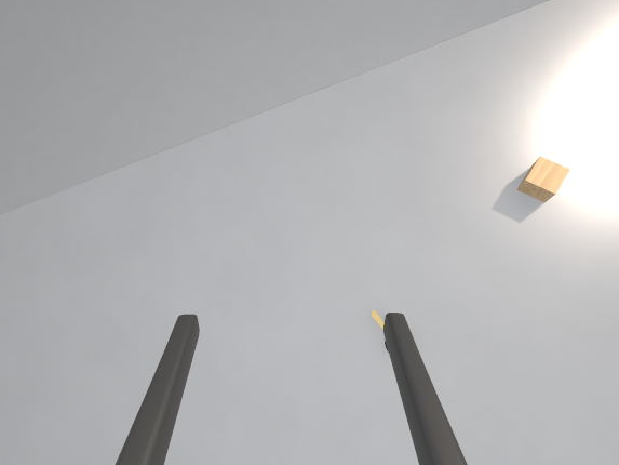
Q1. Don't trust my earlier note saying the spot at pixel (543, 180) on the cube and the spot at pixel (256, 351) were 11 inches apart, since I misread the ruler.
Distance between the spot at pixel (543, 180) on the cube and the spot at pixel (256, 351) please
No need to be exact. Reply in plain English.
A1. I get 12 inches.

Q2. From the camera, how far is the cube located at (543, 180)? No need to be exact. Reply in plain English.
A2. It's 13 inches away.

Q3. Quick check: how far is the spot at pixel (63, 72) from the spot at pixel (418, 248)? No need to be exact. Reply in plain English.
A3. The distance is about 73 inches.

